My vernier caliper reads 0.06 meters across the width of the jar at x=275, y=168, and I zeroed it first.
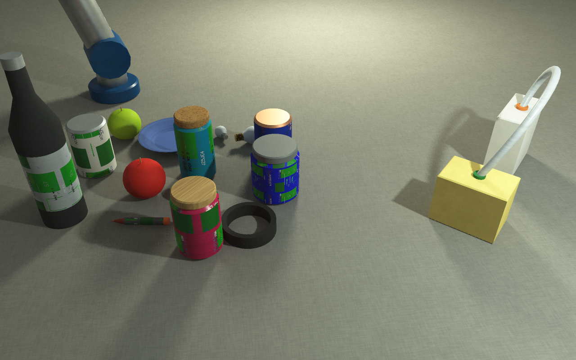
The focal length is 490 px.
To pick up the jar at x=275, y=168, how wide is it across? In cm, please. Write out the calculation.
True size = 6.0 cm (from the question)
So the width is 6.0 cm.
